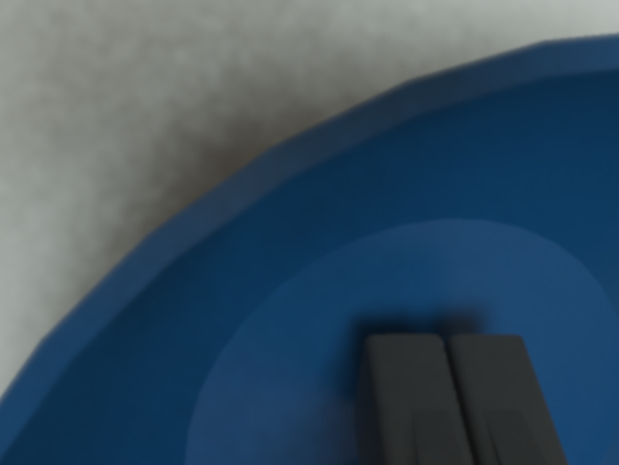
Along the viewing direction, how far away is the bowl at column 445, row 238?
about 107 millimetres

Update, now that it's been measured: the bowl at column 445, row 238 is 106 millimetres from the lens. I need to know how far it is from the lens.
106 millimetres

